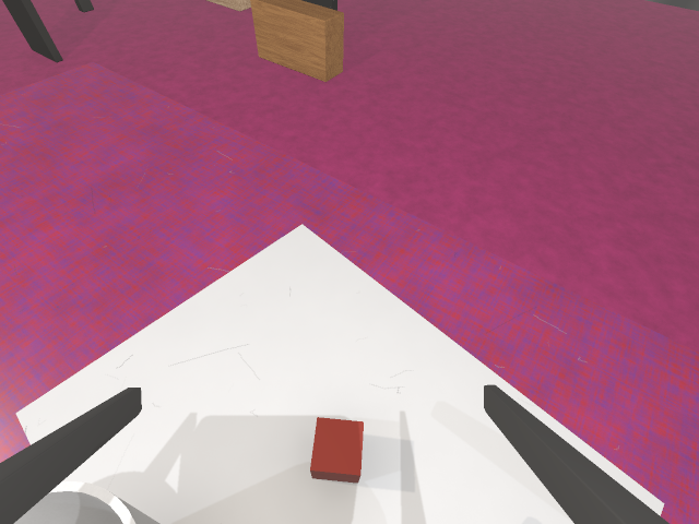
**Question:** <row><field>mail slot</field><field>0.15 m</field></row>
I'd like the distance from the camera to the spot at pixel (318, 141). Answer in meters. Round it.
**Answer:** 1.66 m

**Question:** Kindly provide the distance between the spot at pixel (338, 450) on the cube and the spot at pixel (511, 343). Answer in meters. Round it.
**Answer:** 0.16 m

